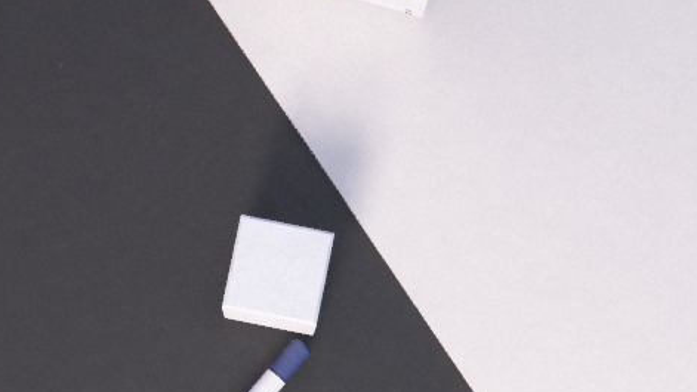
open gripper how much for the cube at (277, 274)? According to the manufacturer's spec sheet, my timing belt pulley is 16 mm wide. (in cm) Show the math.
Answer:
Distance ≈ 38.1 cm
Opposite edges: (231, 265), (323, 284)
Size in pixels = sqrt((323 - 231)^2 + (284 - 265)^2) = 94 px
Focal length ≈ 1290 px
Physical size = distance * size in pixels / focal length = 38.1 * 94 / 1290 = 2.8 cm
